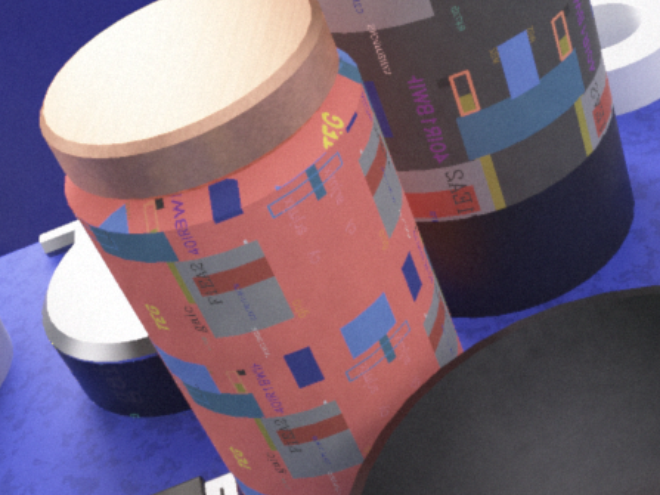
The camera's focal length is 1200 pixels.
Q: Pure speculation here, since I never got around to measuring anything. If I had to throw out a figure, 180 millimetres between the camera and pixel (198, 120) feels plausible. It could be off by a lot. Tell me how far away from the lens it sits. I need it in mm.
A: 242 millimetres
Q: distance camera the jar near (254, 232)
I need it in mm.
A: 254 millimetres
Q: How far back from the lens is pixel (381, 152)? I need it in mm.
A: 278 millimetres
